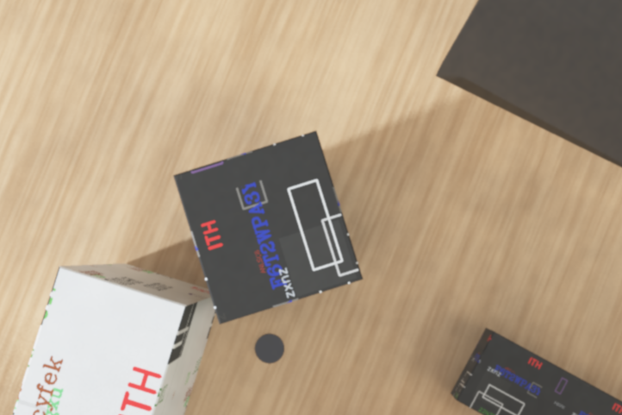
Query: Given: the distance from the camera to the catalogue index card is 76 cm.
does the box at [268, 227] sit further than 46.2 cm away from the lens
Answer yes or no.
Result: yes
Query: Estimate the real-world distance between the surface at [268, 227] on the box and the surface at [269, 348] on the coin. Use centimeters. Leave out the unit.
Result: 21
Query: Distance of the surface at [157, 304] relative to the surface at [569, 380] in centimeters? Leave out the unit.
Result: 27.4
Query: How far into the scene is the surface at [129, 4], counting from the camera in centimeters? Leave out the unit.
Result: 83.2
